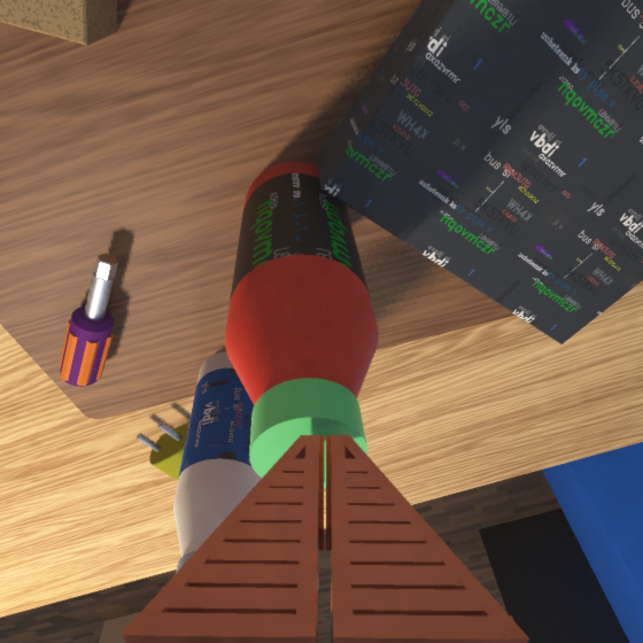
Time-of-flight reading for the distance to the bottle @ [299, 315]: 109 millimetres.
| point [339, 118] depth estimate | 171 millimetres |
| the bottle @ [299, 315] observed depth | 109 millimetres |
